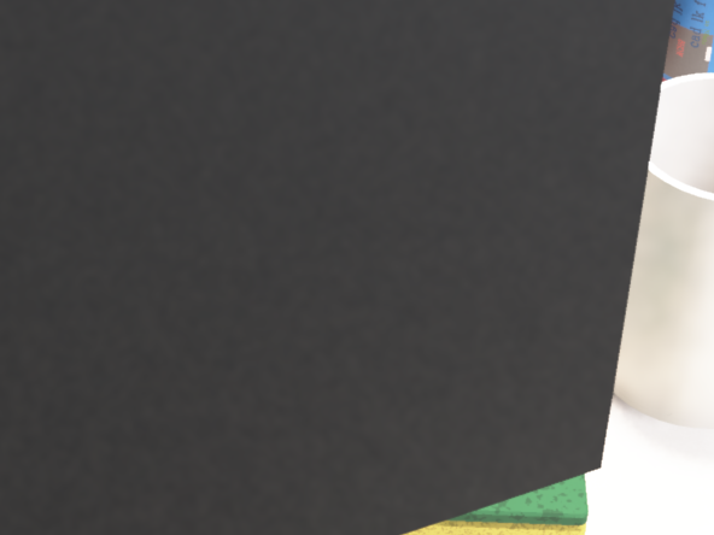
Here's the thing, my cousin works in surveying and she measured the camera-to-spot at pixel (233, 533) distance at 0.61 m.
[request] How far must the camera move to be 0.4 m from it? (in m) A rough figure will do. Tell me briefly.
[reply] That would be 0.21 m.
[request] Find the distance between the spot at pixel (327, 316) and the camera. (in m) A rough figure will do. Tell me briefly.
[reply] The depth is 0.56 m.
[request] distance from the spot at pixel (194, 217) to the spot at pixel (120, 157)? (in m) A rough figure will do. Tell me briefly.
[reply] 0.03 m
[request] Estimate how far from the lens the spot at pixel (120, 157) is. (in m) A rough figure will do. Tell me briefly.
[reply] The depth is 0.49 m.
